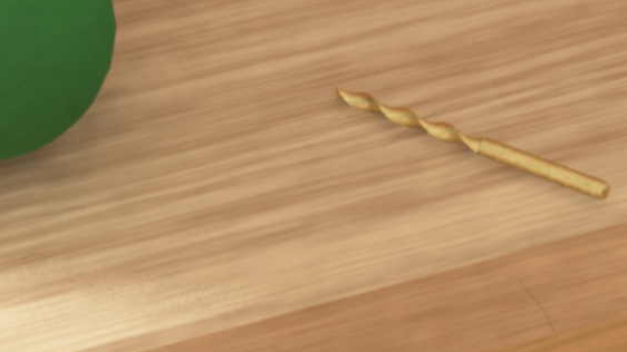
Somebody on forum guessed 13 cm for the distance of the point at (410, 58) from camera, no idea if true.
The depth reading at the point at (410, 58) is 38 cm.
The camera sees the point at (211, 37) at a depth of 39 cm.
